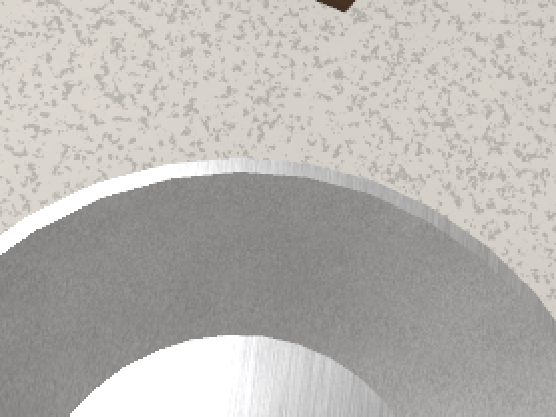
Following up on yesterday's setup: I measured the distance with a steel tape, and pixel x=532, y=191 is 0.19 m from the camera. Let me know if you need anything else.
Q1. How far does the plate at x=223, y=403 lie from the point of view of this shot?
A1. 0.162 m

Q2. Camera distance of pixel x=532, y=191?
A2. 0.19 m

